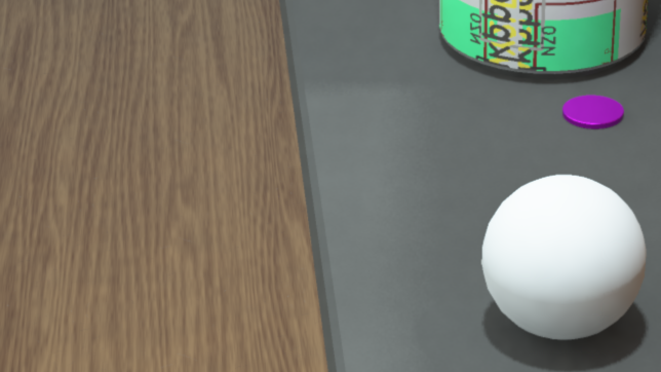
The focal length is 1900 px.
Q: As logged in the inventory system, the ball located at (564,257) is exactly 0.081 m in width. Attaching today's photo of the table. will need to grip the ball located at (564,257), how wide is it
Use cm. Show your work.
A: Physical size = 8.1 cm (your figure)
Answer: 8.1 cm
